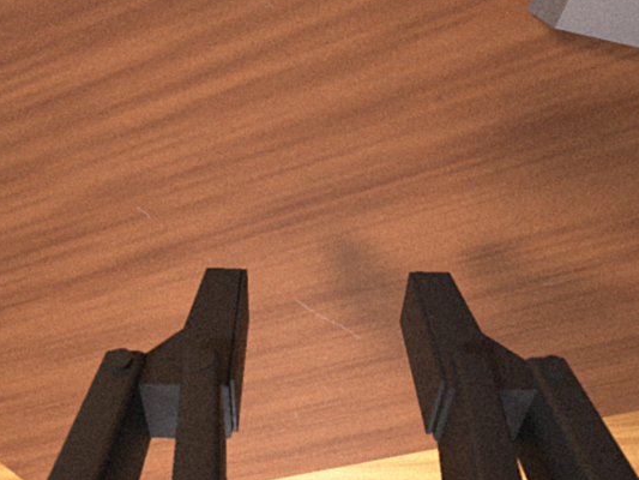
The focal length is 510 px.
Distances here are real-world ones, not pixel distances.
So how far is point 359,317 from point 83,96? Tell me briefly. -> Straight line: 127 millimeters.
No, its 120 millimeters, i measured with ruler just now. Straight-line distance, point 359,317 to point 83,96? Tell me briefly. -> According to the information above, 120 millimeters.
